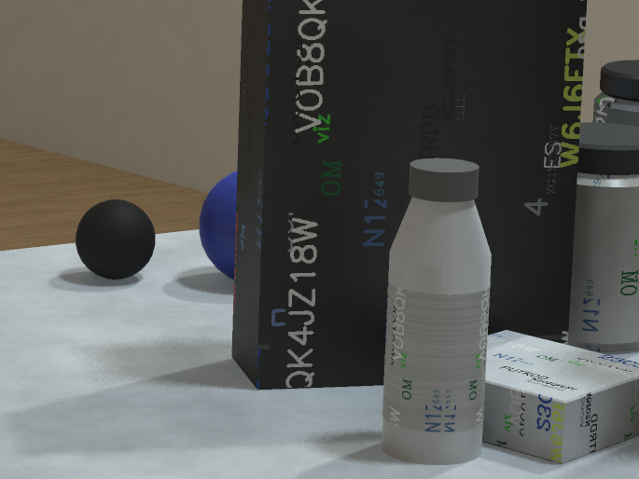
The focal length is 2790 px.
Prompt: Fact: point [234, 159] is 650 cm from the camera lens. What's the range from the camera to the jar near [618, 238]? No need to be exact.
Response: 172 cm from the camera.

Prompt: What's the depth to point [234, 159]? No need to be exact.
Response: The stated value is 650 cm.

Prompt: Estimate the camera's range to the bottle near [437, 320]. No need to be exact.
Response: The depth is 149 cm.

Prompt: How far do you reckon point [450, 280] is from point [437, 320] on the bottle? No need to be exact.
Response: Straight line: 2 cm.

